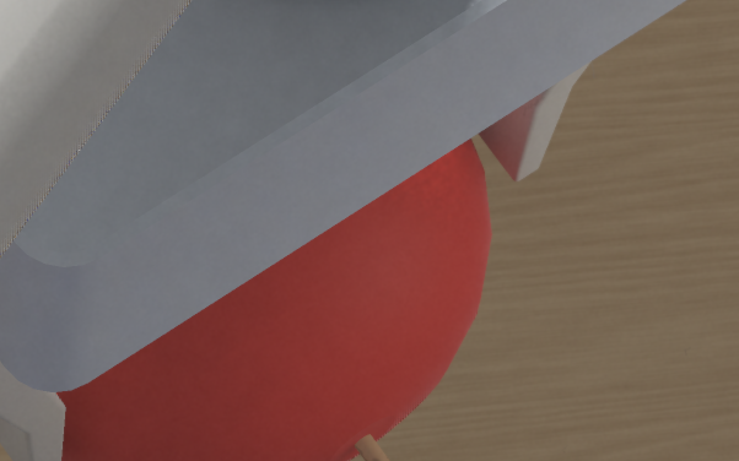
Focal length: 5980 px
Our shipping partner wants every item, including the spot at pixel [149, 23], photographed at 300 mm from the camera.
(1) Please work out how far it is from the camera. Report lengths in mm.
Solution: 413 mm
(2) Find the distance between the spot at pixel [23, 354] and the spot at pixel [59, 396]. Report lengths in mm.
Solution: 103 mm
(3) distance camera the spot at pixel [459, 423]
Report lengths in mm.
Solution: 2159 mm
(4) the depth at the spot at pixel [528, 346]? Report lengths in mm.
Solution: 2180 mm
